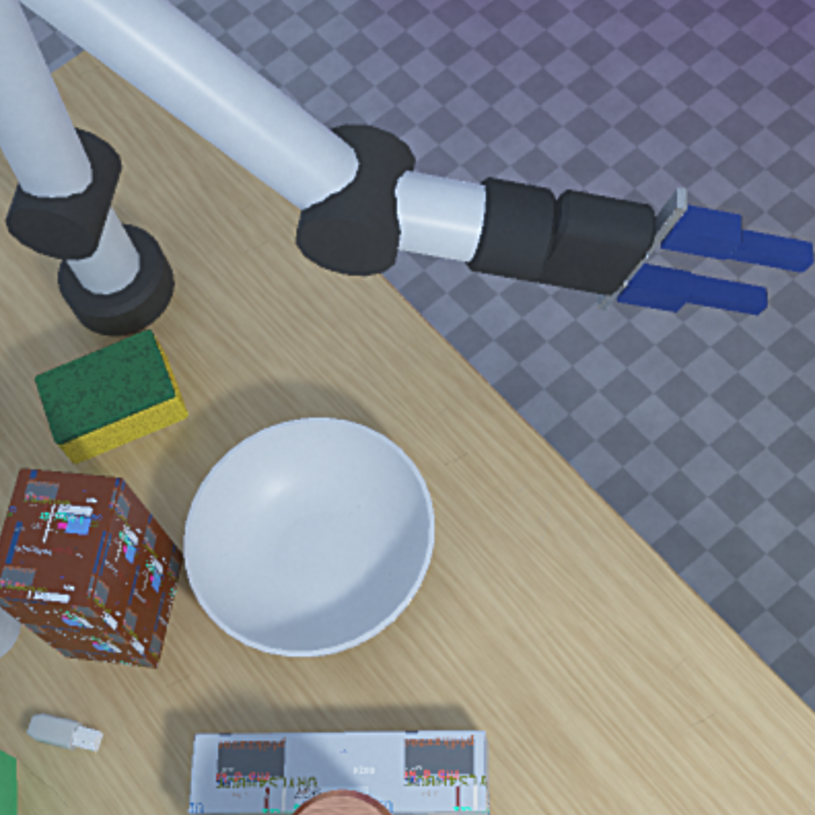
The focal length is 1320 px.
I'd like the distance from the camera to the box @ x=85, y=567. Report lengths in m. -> ~0.728 m
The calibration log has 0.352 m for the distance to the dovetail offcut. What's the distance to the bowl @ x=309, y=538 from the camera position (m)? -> ~0.855 m
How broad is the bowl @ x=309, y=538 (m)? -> ~0.154 m
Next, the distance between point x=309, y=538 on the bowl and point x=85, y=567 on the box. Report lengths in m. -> ~0.171 m
